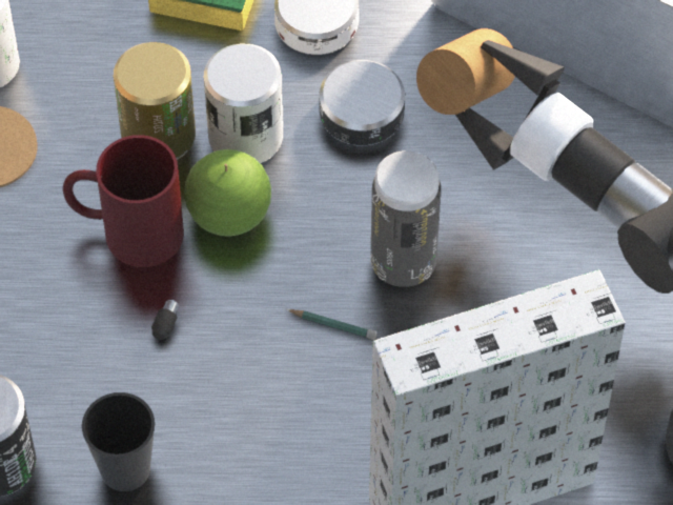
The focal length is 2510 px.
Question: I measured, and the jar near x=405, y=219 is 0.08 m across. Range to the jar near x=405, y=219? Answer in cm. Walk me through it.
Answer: Real size ≈ 8.0 cm (given)
Endpoints: (371, 216), (438, 220)
Size in pixels = √((438 − 371)² + (220 − 216)²) = 67 px
Depth = focal length × real size ÷ size in pixels = 2510 × 8.0 ÷ 67 = 299.7 cm
